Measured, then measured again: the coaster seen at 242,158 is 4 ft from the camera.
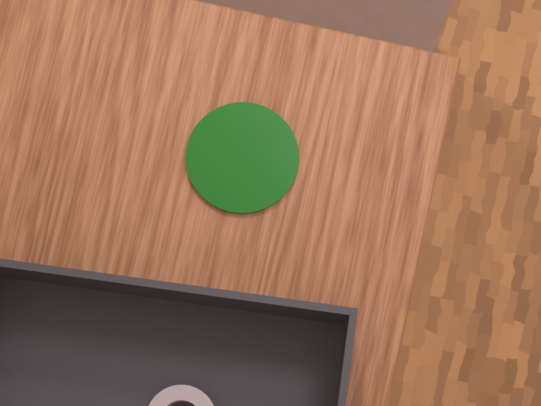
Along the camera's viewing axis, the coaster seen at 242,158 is 4 ft out.
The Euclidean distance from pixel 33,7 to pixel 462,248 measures 3 ft.
